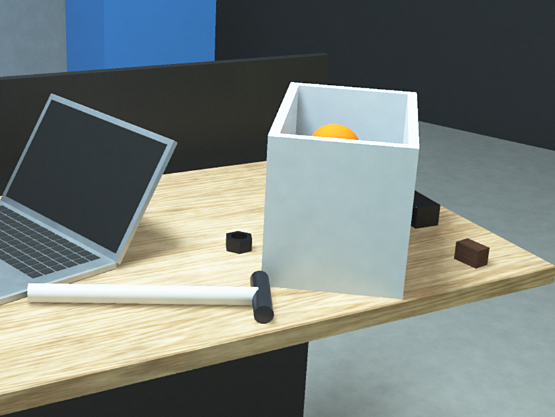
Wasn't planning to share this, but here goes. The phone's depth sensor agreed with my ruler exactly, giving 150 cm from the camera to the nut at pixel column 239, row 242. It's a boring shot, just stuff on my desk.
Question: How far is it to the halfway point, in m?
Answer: 0.75 m

